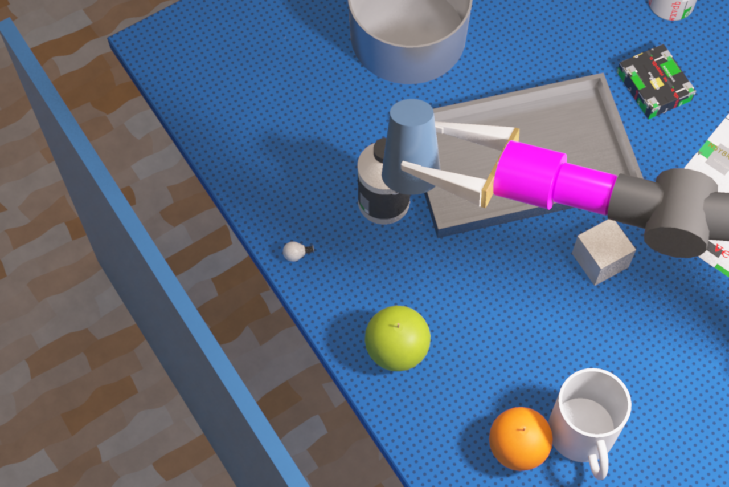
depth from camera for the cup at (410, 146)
About 4.7 ft.

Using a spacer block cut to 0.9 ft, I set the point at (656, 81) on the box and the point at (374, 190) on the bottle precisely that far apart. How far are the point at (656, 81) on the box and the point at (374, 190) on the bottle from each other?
0.9 ft.

